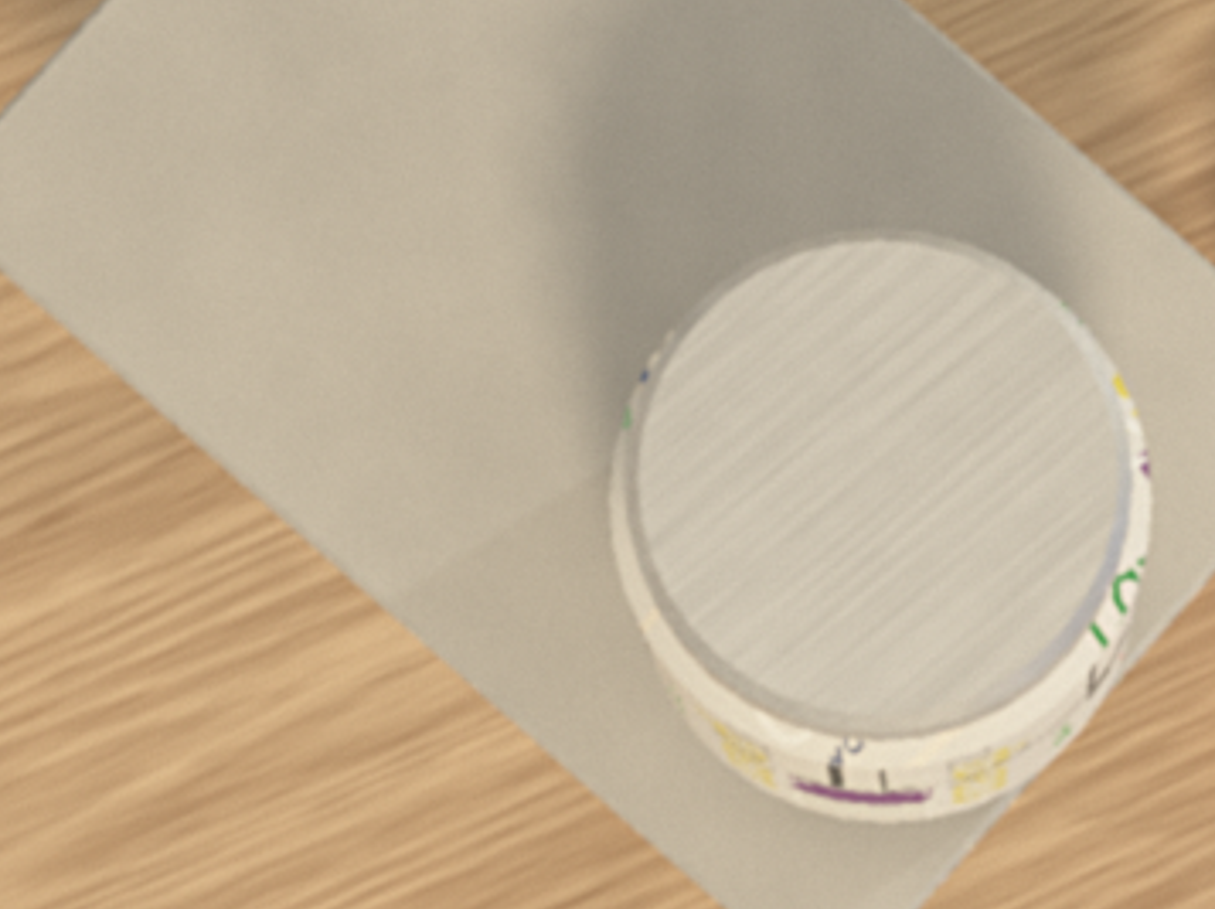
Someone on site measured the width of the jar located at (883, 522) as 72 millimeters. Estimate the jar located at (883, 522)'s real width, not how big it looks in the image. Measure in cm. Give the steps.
True span ≈ 7.2 cm (your figure)
There's nothing to calculate: the width is 7.2 cm.
